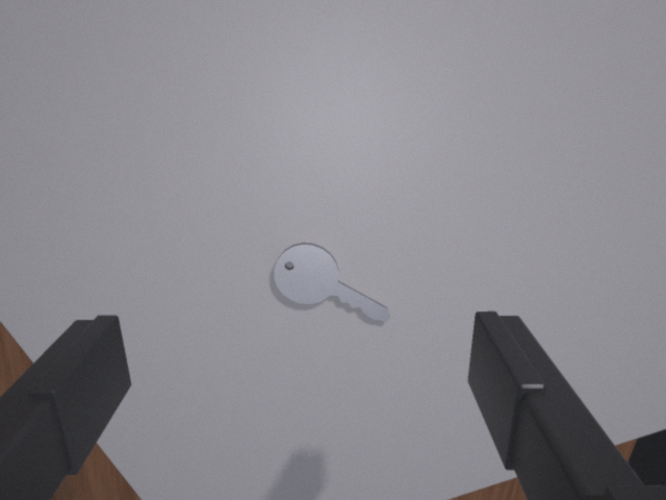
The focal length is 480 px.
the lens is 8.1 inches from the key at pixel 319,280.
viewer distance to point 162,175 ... 7.7 inches
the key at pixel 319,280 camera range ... 8.1 inches
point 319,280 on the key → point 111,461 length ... 5.9 inches
